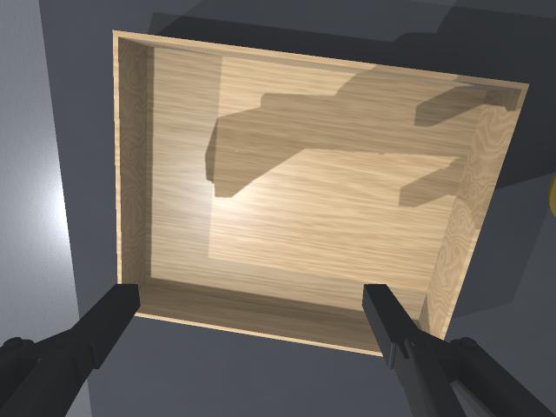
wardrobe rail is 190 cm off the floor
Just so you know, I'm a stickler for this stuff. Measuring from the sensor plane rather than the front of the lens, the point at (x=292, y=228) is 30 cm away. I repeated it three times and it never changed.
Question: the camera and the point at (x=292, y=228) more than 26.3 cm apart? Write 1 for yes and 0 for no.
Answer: 1

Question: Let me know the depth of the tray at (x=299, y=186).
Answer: 28.8 cm.

